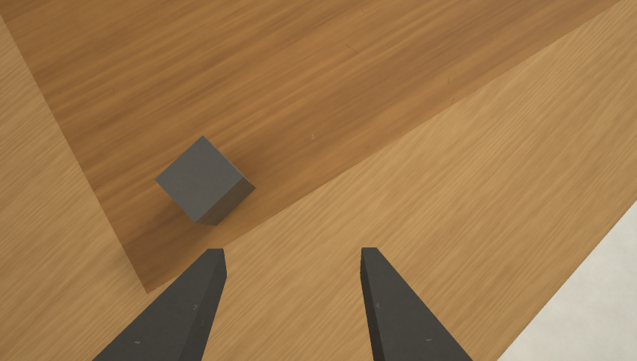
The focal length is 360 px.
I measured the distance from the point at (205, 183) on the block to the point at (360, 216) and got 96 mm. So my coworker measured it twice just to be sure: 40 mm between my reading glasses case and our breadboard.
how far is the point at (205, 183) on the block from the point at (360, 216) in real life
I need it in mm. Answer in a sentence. The Euclidean distance from the point at (205, 183) on the block to the point at (360, 216) measures 96 mm.
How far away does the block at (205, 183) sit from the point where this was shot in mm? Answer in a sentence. The distance from the camera to the block at (205, 183) is 190 mm.
